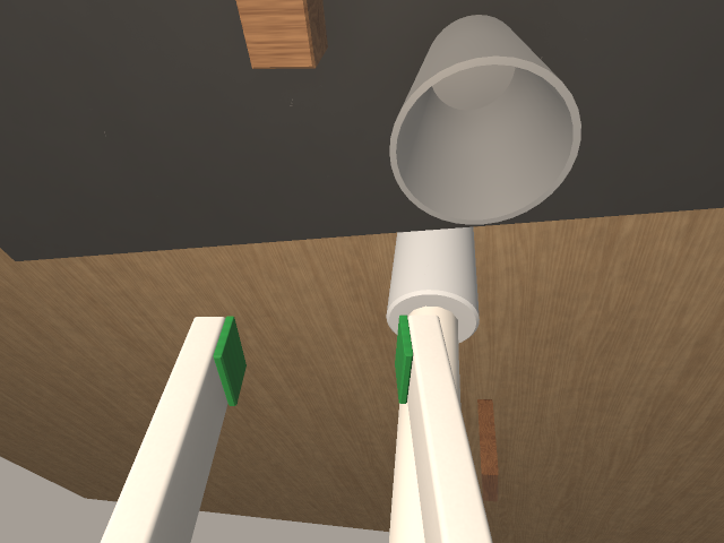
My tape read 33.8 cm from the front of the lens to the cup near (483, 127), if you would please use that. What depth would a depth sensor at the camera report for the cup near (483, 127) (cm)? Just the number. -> 33.8
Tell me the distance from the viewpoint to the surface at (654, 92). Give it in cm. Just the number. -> 33.2
